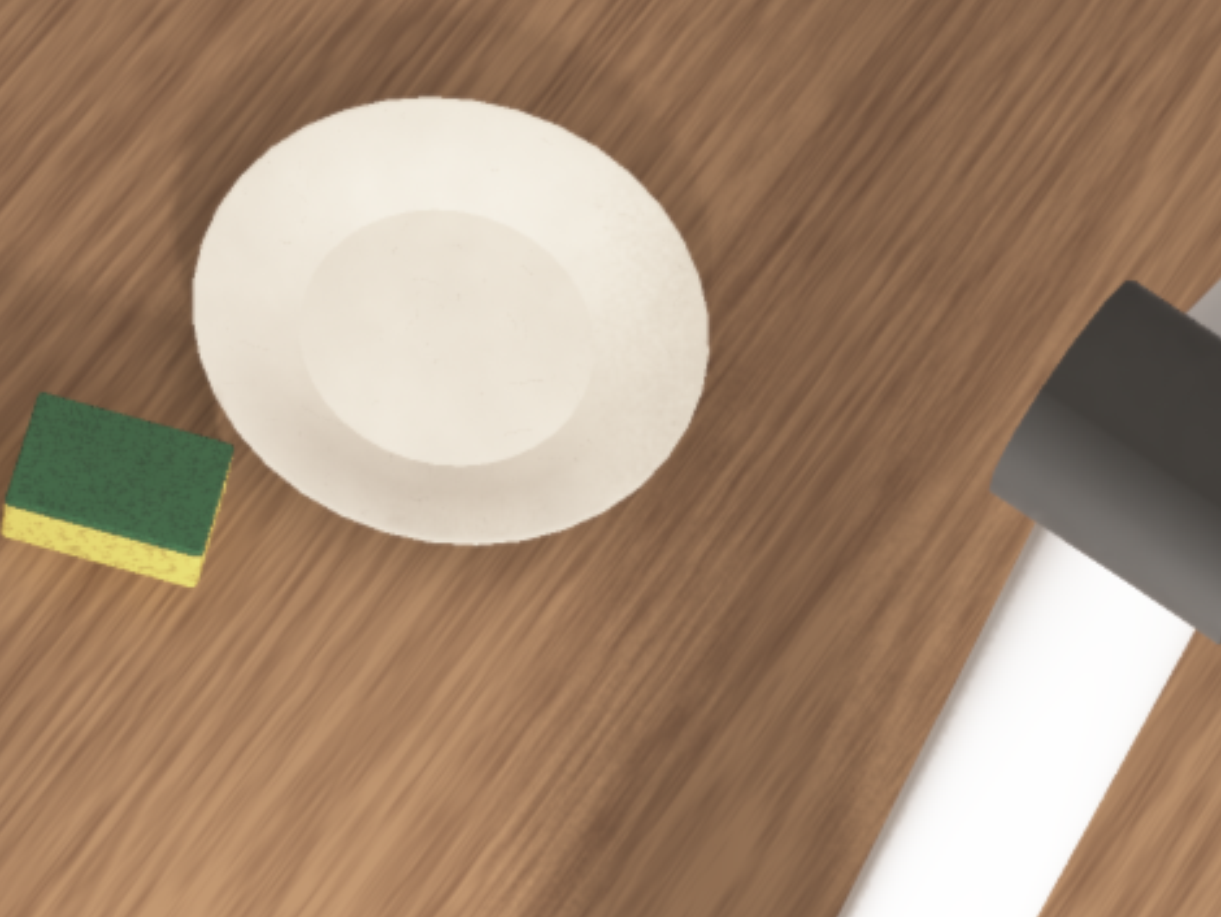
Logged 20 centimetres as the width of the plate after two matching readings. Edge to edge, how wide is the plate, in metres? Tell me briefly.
0.2 m wide.

